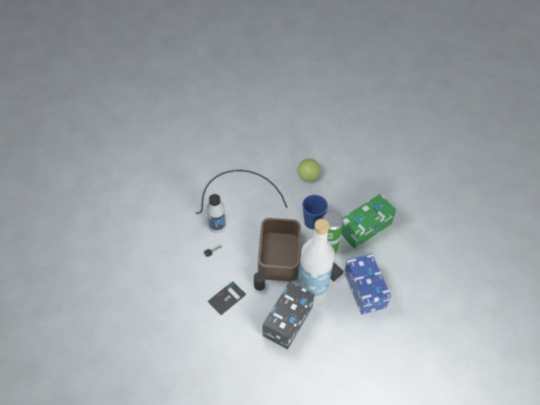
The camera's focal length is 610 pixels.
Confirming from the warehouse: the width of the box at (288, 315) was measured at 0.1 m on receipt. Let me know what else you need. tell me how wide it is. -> 0.1 m.
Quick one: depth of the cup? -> 2.14 m.
